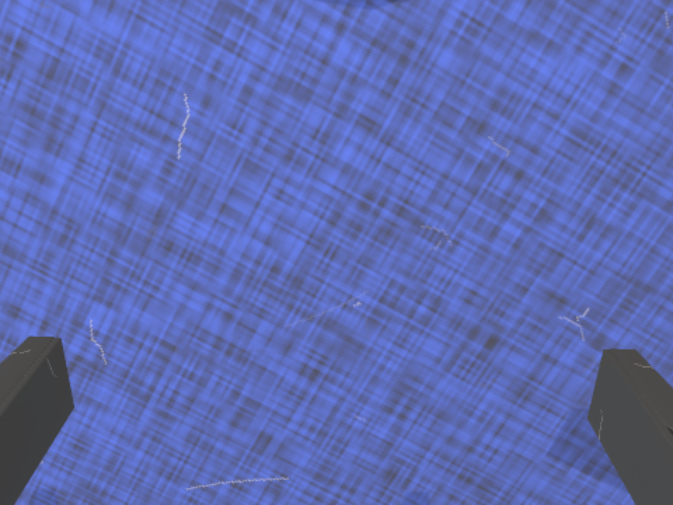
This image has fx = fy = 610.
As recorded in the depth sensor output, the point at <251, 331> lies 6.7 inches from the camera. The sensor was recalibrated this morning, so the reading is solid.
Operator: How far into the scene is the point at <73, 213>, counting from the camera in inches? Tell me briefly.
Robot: The camera is 6.4 inches from the point at <73, 213>.
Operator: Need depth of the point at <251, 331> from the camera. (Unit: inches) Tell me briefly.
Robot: It's 6.7 inches.
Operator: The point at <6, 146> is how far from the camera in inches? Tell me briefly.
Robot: 6.3 inches from the camera.
